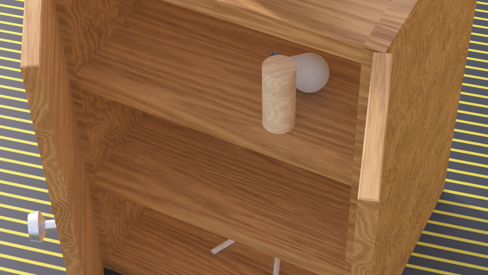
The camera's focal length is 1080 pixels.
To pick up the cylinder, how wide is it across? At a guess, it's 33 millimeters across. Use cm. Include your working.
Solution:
Depth ≈ 88.5 cm
Edges: (262, 94), (295, 94)
Span in the image = 295 - 262 = 33 px
True span = depth · span in the image / focal length = 88.5 · 33 / 1080 = 2.7 cm
